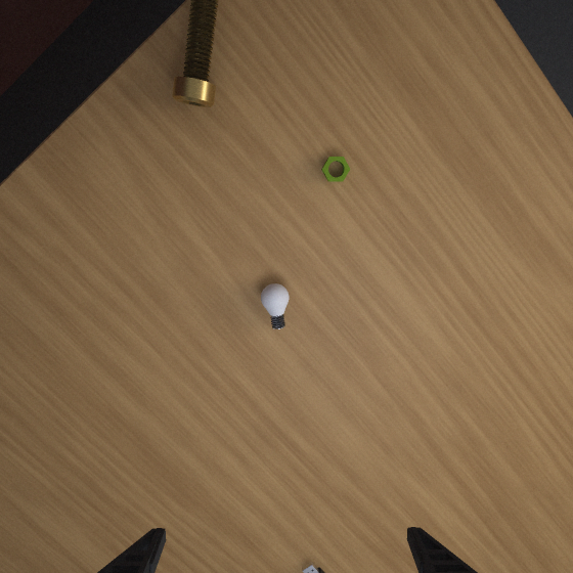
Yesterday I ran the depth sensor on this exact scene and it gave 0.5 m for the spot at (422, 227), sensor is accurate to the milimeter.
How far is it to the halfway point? 0.25 m
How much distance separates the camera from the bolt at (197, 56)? 0.43 m
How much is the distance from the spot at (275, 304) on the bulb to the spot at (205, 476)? 0.245 m
